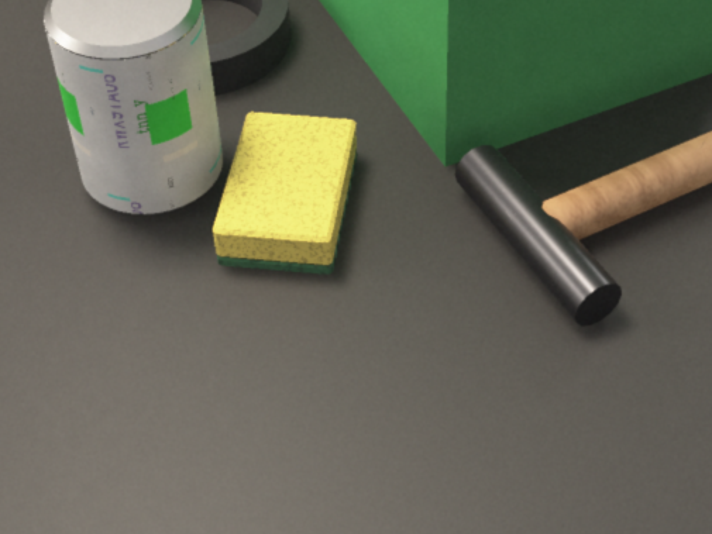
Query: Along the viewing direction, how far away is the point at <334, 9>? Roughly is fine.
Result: Around 83cm
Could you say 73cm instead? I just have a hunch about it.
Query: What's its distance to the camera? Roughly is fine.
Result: Around 83cm
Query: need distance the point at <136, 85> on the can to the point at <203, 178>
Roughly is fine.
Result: Around 8cm
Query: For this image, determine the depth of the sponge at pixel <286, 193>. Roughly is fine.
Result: Around 70cm
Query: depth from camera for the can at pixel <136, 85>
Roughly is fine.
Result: Around 66cm
